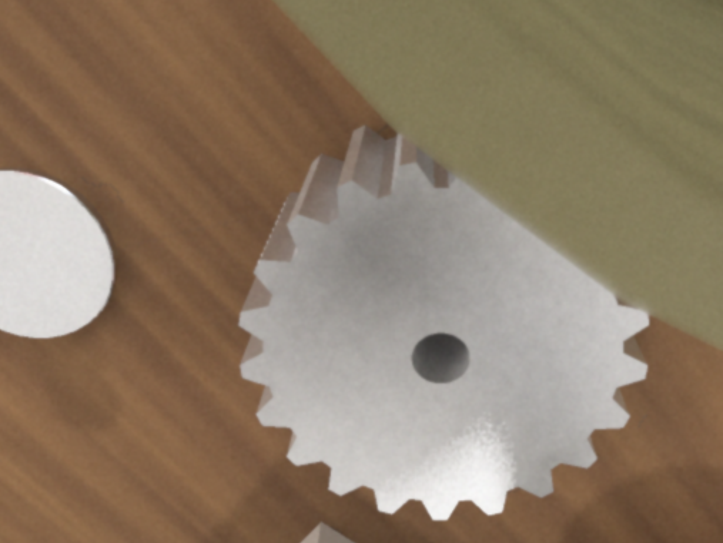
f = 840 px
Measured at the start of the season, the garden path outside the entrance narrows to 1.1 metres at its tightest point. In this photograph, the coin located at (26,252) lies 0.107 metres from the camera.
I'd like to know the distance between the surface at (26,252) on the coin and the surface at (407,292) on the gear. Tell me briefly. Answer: I get 0.052 metres.
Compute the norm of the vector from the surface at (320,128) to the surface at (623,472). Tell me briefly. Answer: 0.064 metres
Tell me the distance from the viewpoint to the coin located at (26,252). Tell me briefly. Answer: I'll go with the given 0.107 metres.
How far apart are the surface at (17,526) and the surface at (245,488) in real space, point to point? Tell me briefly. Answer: Straight line: 0.037 metres.
